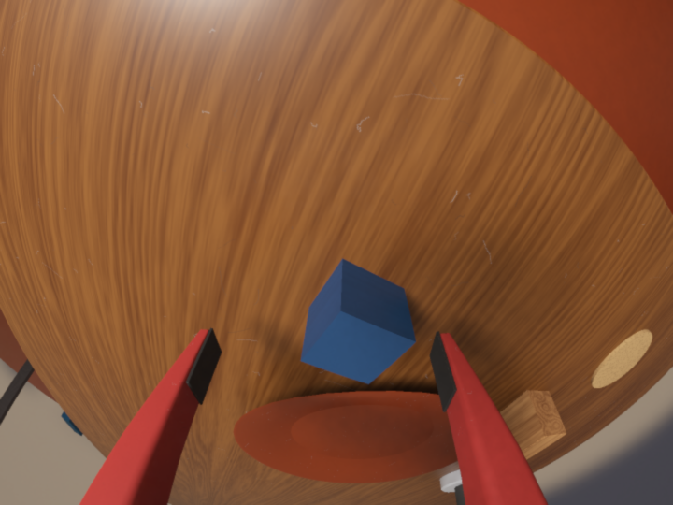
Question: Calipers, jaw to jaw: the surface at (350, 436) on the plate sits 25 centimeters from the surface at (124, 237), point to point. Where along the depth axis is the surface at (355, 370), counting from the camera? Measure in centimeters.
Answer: Approximately 13.3 cm.

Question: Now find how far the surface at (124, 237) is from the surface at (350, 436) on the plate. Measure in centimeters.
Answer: 25 cm.

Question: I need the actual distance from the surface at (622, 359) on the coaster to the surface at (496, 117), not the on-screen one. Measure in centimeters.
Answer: Approximately 30.2 cm.

